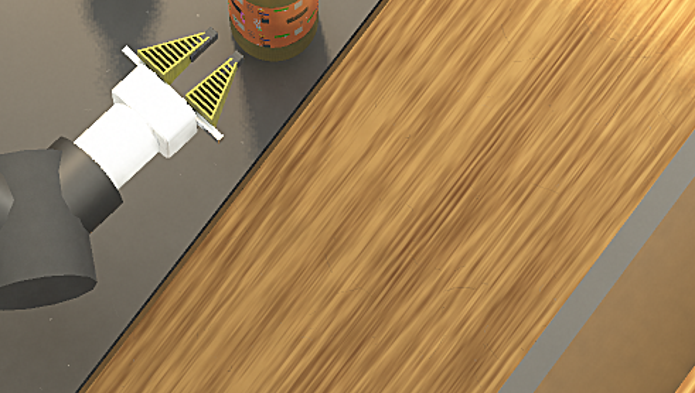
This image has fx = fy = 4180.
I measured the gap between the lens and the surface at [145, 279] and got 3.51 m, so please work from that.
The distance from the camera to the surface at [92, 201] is 3.25 m.
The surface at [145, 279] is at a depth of 3.51 m.
